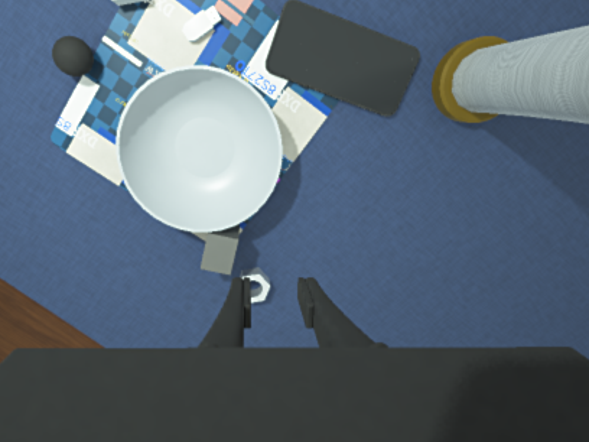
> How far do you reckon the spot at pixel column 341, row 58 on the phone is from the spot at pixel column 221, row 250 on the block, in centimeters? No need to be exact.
25
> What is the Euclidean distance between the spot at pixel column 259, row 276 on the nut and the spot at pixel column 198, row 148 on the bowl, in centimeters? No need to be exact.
18
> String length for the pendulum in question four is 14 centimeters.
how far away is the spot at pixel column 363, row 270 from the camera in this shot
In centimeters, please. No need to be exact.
50
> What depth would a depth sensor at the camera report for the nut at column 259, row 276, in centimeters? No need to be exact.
46
